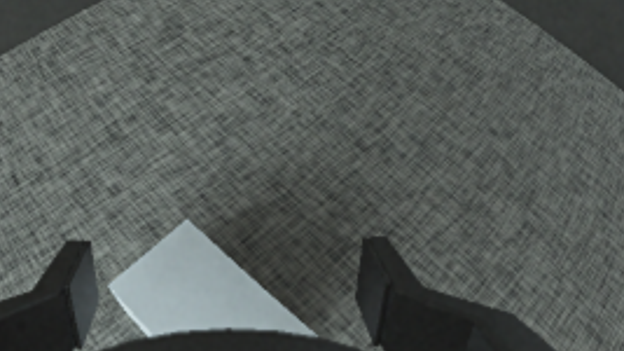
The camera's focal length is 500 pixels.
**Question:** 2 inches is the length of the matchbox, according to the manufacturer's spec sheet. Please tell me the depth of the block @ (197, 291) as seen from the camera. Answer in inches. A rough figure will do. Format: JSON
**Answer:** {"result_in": 7}

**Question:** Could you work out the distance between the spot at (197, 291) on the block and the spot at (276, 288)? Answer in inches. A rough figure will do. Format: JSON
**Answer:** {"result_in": 2}

